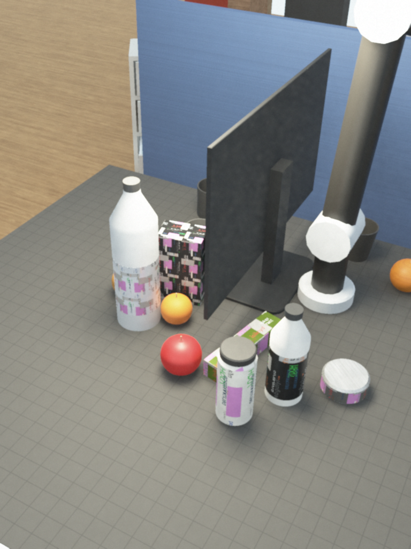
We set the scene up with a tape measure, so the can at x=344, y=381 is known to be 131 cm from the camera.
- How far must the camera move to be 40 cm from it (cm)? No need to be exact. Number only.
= 91
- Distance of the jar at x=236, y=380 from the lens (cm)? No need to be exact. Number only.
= 118
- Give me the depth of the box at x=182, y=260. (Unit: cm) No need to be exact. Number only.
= 149
